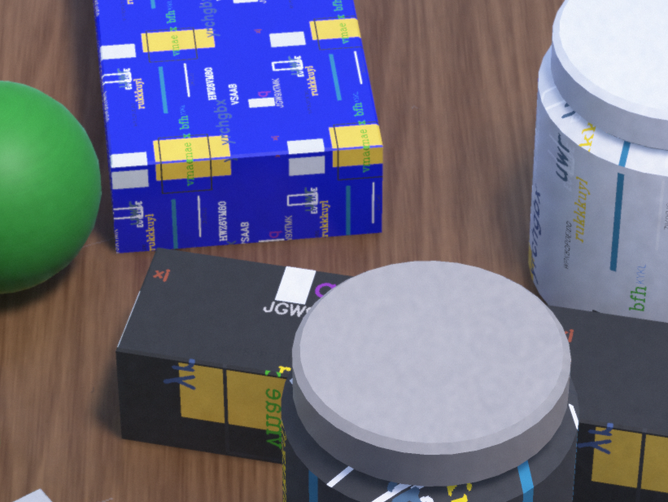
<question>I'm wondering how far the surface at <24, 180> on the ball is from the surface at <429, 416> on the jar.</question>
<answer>21.7 centimeters</answer>
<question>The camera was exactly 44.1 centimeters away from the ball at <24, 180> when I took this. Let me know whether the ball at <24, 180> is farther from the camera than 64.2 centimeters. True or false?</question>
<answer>false</answer>
